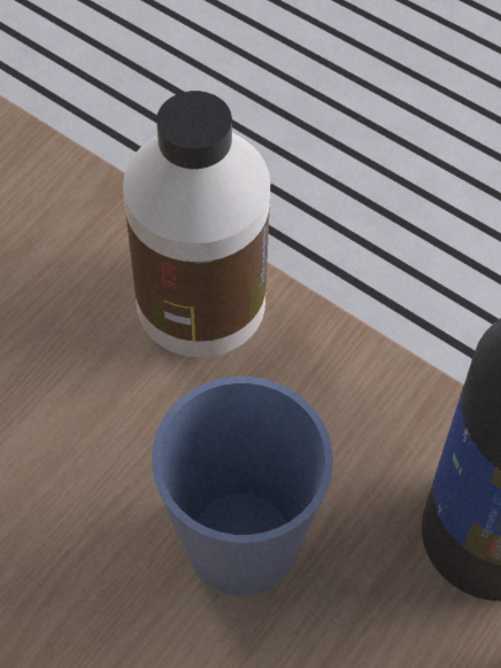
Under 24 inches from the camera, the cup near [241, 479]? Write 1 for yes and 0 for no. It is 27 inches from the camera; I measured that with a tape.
0

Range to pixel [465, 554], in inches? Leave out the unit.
25.2

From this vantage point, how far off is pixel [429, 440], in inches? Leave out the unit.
28.4

